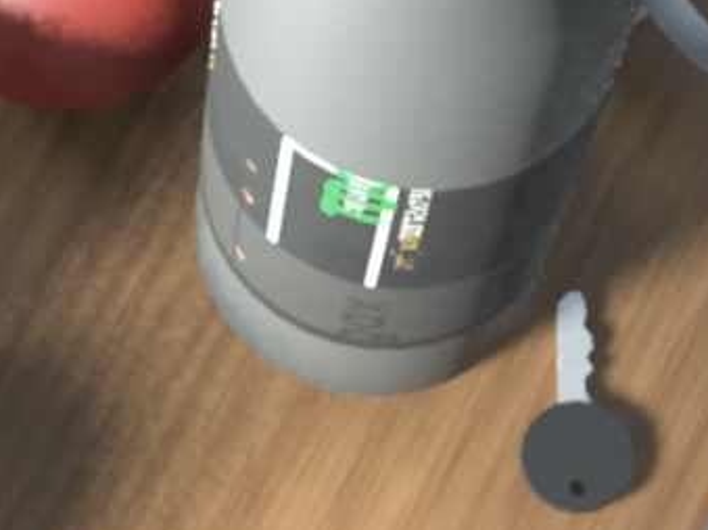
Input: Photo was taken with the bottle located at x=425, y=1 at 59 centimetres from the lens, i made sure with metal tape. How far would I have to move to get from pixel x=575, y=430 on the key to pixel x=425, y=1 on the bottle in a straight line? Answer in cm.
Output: approx. 19.2 centimetres
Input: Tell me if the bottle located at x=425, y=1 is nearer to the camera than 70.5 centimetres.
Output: yes
